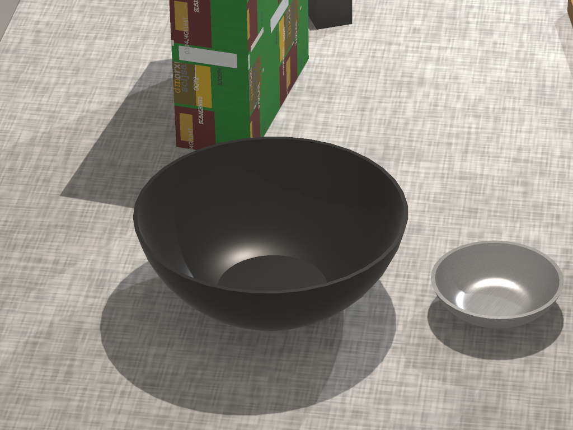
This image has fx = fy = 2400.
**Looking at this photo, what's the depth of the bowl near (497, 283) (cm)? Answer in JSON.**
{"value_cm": 174}

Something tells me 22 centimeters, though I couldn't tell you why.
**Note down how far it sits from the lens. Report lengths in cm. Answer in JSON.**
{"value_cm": 174}

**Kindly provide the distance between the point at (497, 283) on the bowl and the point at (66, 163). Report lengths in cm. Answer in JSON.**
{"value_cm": 37}

